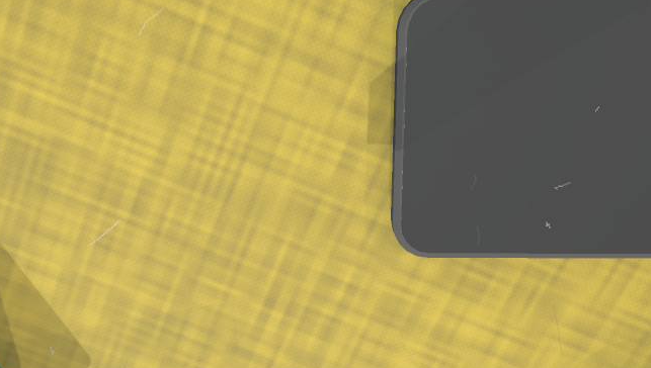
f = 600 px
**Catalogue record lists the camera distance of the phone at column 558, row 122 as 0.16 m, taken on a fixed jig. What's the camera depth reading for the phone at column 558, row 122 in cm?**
16 cm

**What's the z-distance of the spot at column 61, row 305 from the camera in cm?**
18.2 cm

